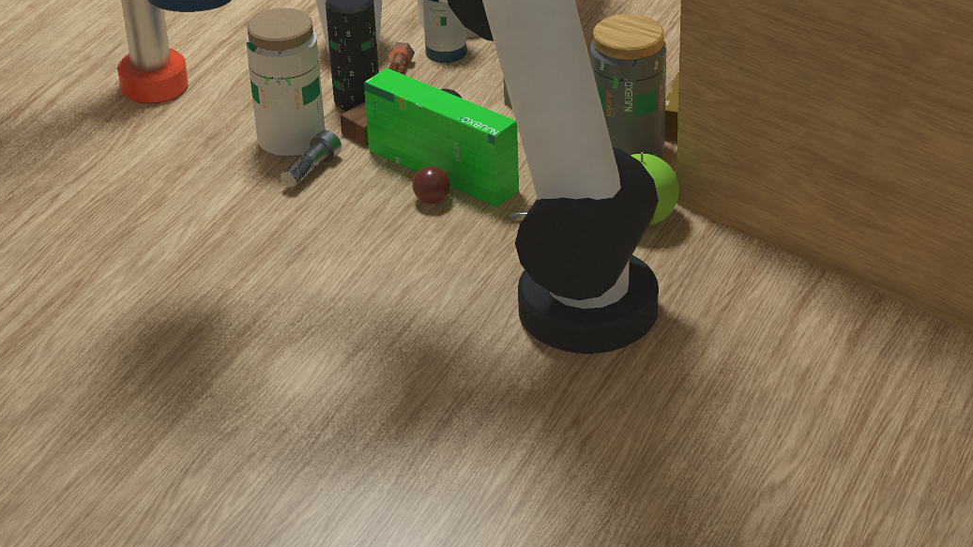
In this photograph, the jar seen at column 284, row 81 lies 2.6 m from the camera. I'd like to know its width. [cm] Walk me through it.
Depth ≈ 260.0 cm, as given
Opposite edges: (252, 85), (320, 79)
Size in the image = √((320 - 252)² + (85 - 79)²) = 68 px
Focal length ≈ 2040 px
True size = depth × size in the image / focal length = 260.0 × 68 / 2040 = 8.7 cm
